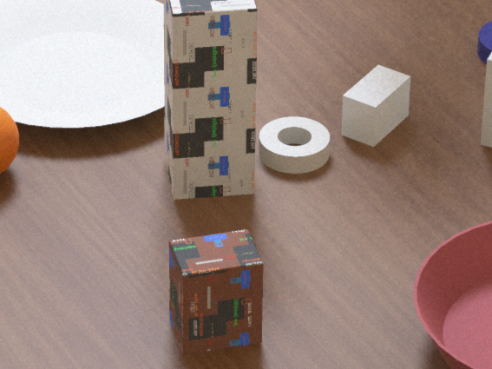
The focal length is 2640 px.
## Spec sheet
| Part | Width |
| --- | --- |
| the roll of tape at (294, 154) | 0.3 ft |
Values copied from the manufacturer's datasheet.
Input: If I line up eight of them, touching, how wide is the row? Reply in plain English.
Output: It works out to 2.4 ft.
